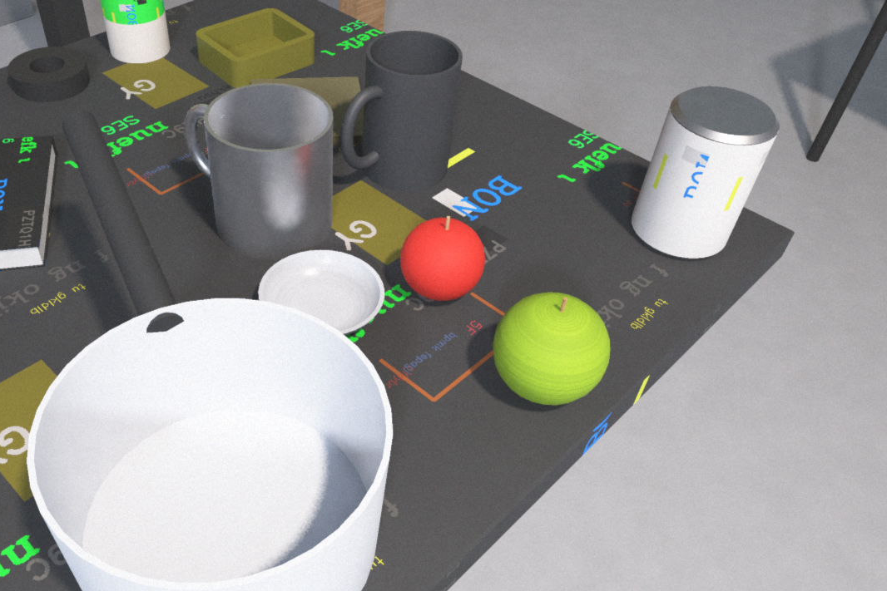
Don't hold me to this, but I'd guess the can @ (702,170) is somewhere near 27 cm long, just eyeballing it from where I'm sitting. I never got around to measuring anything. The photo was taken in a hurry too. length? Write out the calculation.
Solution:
Depth ≈ 59.9 cm
Opposite edges: (661, 253), (736, 91)
Size in pixels = √((736 − 661)² + (253 − 91)²) = 179 px
Focal length ≈ 810 px
Real size = depth × size in pixels / focal length = 59.9 × 179 / 810 = 13.2 cm
